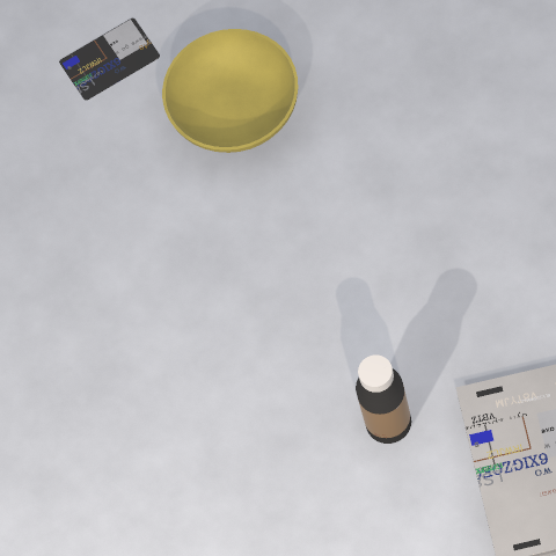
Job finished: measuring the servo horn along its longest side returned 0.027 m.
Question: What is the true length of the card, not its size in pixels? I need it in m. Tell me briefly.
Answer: 0.08 m or so.

